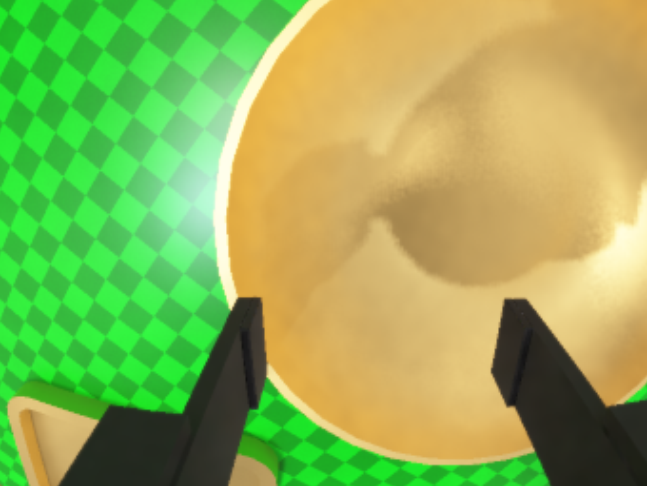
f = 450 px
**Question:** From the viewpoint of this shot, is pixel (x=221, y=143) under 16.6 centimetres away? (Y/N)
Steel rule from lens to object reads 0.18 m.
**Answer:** N

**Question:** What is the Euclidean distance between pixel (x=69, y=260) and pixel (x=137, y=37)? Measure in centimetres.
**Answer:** roughly 10.9 centimetres

